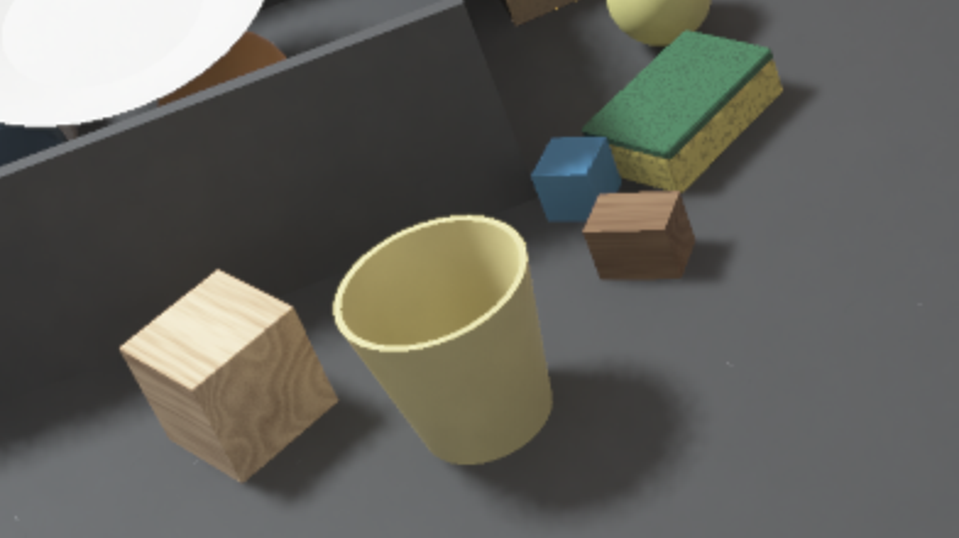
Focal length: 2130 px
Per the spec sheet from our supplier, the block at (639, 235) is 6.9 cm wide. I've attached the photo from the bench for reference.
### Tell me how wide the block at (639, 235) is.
6.9 cm

